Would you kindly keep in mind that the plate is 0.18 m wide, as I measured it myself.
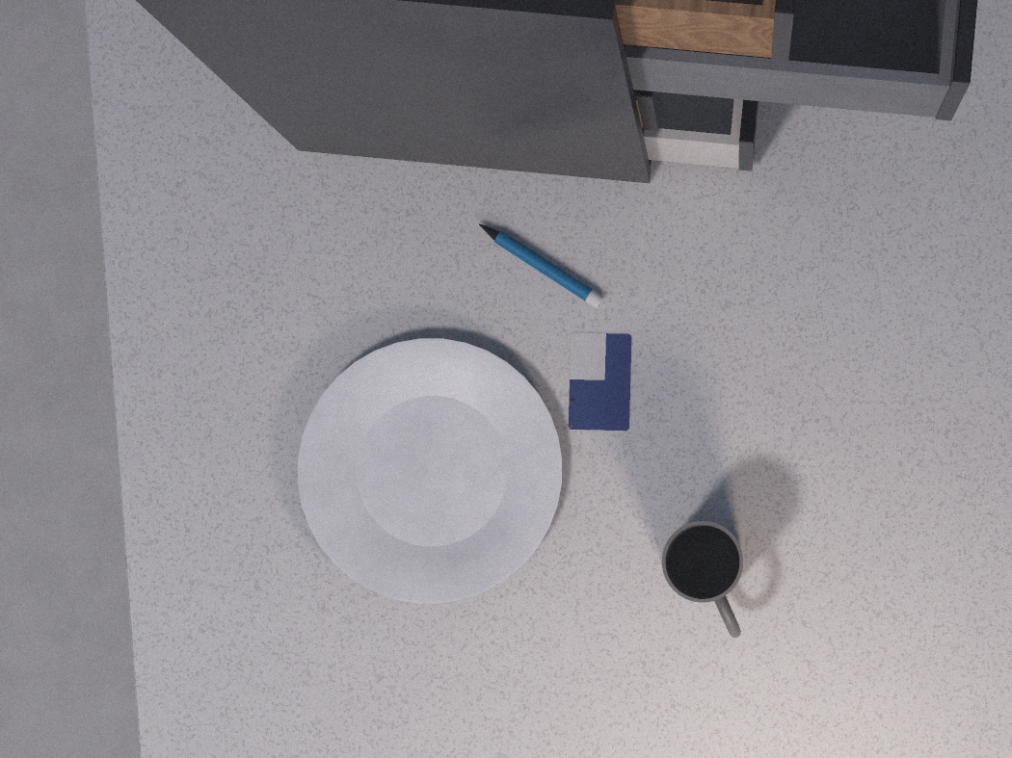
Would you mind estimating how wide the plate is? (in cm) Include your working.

Physical size ≈ 18.0 cm (as stated)
No estimate is needed, so the answer is 18.0 cm.
